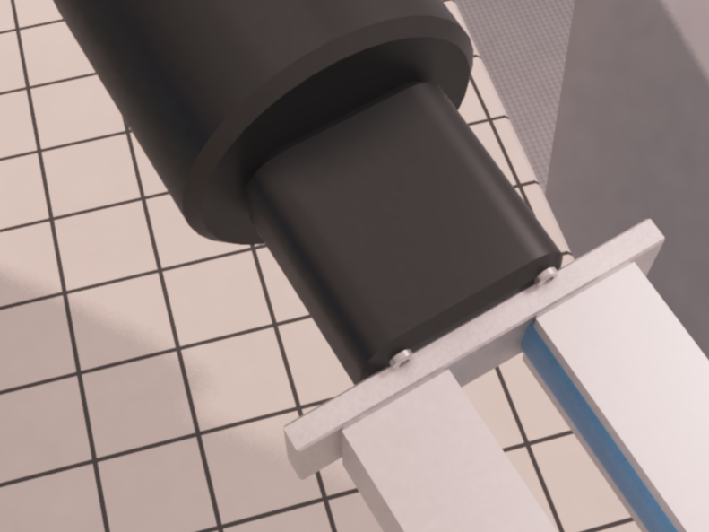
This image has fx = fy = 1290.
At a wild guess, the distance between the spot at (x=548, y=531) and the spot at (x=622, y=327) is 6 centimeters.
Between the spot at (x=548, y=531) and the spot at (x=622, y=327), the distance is 4.4 centimeters.
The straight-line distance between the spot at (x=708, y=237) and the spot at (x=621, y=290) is 70.8 centimeters.
